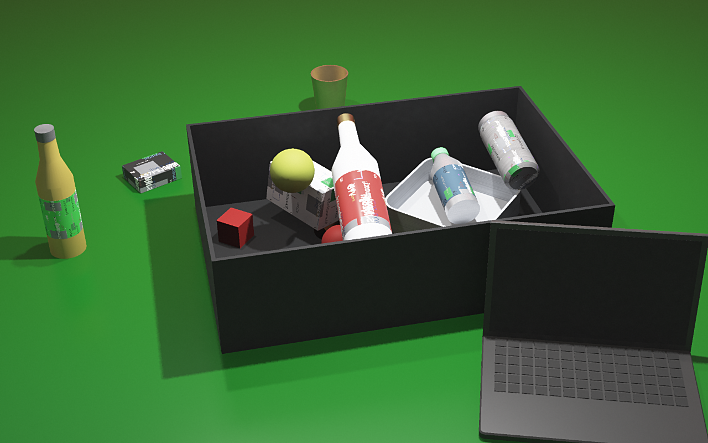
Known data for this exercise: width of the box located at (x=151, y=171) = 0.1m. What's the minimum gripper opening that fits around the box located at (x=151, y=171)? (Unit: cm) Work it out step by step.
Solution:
Actual span = 10.0 cm (as stated)
So the width is 10.0 cm.
